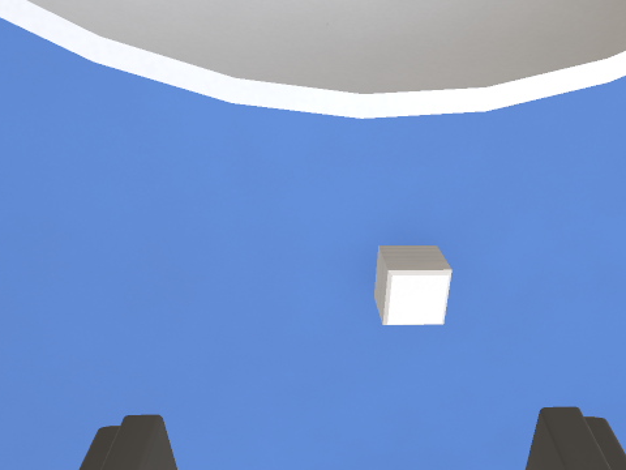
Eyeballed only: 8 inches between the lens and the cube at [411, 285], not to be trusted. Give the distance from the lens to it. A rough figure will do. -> Depth: 5 inches.
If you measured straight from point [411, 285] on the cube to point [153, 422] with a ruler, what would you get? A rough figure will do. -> approx 3 inches
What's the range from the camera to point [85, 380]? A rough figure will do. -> Depth: 6 inches.
